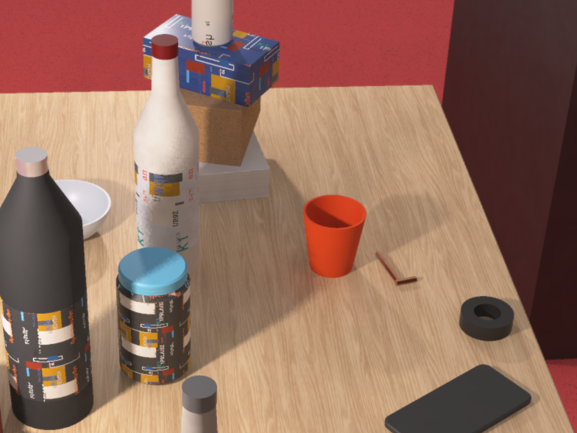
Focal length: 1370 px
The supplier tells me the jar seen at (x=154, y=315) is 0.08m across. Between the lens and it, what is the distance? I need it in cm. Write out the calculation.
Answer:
True size = 8.0 cm (as stated)
Opposite edges: (117, 315), (190, 315)
Apparent size = 190 - 117 = 73 px
Distance from the camera = focal length · true size / apparent size = 1370 · 8.0 / 73 = 150.1 cm
